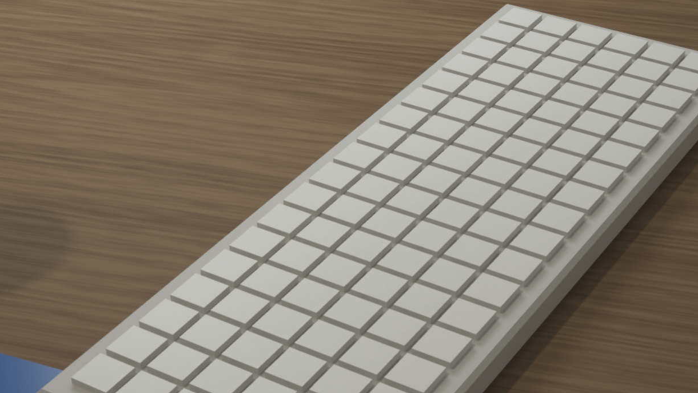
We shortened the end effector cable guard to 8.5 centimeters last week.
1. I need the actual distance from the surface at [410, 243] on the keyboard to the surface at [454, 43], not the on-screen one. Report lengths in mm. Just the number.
209
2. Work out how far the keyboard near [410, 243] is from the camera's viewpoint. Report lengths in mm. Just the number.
616
